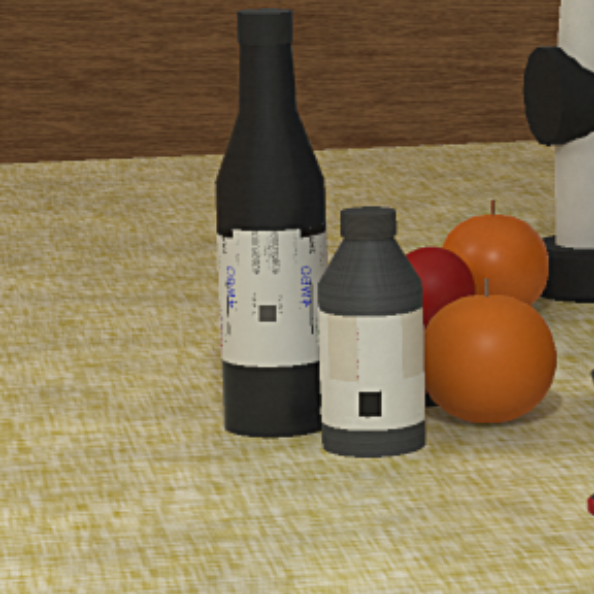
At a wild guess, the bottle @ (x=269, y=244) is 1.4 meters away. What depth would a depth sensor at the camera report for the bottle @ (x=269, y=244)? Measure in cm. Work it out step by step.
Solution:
Actual size ≈ 23.3 cm
Edge pixels: (264, 8), (278, 435)
Apparent size = √((278 - 264)² + (435 - 8)²) = 427 px
Focal length ≈ 2730 px
Depth = focal length · actual size / apparent size = 2730 · 23.3 / 427 = 149.0 cm
